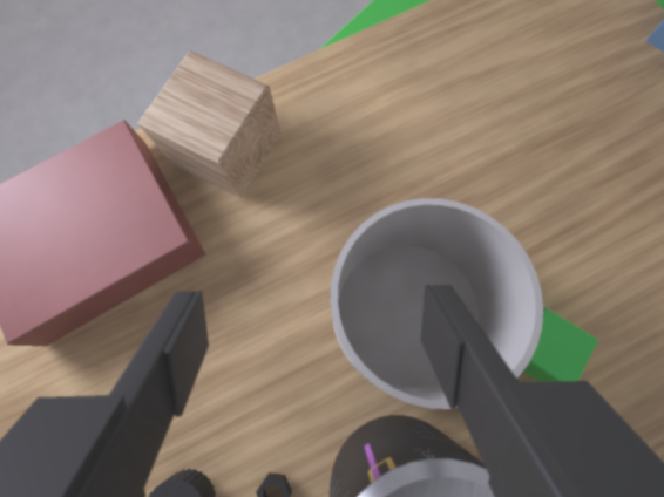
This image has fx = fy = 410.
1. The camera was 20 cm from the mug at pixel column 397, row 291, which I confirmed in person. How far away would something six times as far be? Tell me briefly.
Going by the figure you gave, it's 120 cm.
